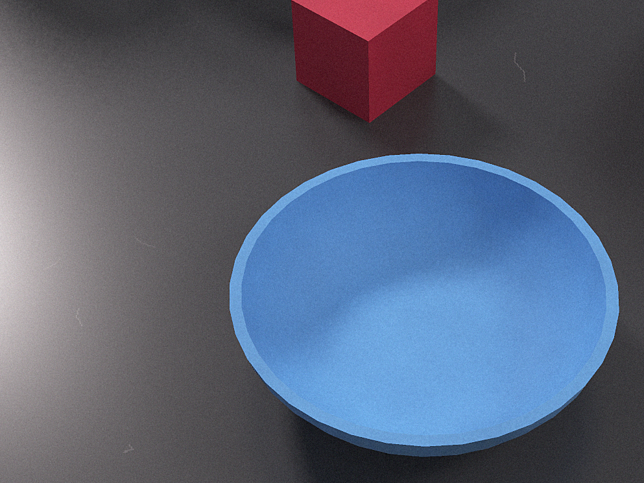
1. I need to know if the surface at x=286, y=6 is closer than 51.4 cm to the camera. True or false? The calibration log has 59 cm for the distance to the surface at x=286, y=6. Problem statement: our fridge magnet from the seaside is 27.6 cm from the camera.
False
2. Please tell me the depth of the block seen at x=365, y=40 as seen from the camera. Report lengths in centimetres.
The block seen at x=365, y=40 has a depth from the camera of 50.1 cm.
